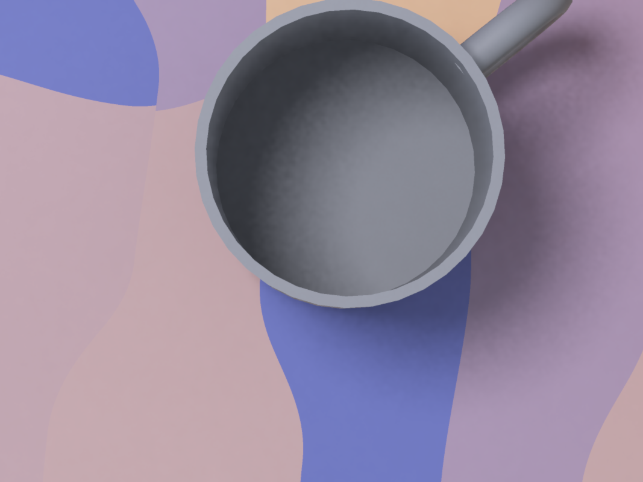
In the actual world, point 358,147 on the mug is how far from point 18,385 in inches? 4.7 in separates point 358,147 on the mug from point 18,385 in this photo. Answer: 4.7 in
